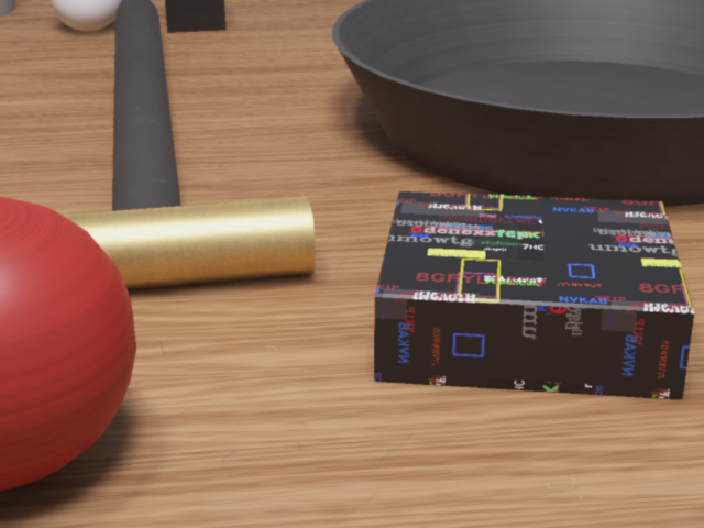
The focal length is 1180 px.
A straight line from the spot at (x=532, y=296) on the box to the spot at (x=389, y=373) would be 47 millimeters long.
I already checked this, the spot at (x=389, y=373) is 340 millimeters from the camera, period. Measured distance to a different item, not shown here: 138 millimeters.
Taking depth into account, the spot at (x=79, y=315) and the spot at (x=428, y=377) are 110 millimeters apart.
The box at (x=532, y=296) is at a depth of 328 millimeters.
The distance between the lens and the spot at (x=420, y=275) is 340 millimeters.
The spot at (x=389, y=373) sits 340 millimeters from the camera.
